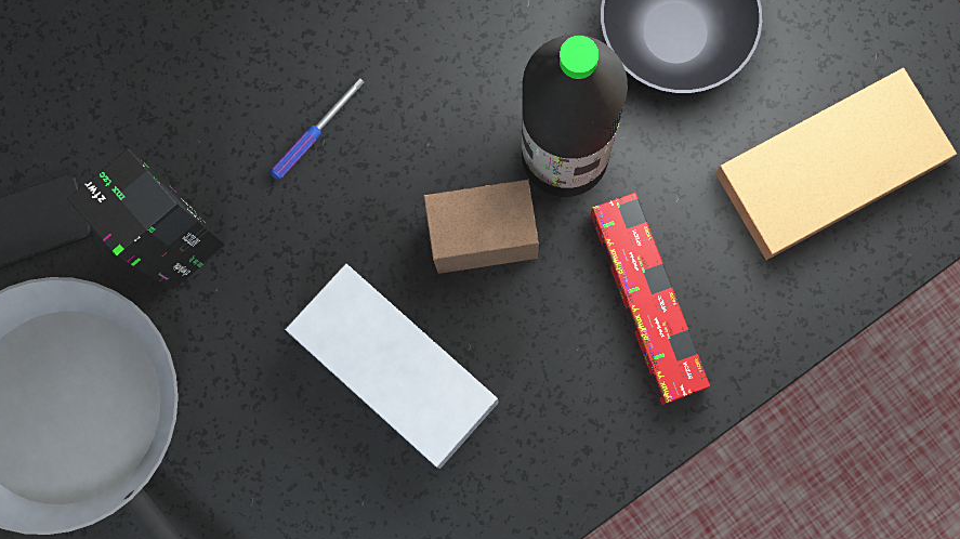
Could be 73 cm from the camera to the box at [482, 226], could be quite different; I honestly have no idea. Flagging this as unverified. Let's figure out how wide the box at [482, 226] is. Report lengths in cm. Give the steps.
Depth ~ 124.2 cm
Edges: (430, 234), (534, 218)
Size in pixels = sqrt((534 - 430)**2 + (234 - 218)**2) = 105 px
Focal length ~ 1330 px
True size = depth * size in pixels / focal length = 124.2 * 105 / 1330 = 9.8 cm
